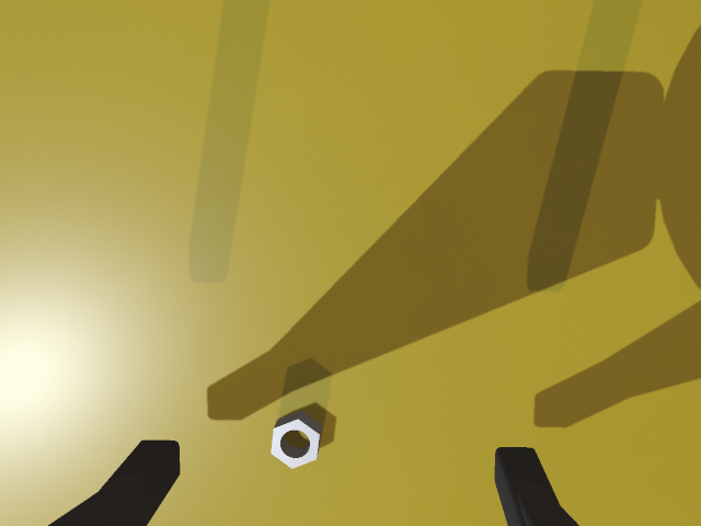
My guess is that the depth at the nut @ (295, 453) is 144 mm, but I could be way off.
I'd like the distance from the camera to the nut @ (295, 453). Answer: Roughly 155 mm from the viewpoint.
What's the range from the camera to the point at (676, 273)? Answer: Maybe 146 mm.
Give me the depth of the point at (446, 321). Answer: That's 151 mm.
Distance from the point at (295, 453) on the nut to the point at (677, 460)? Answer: I'd say 82 mm.
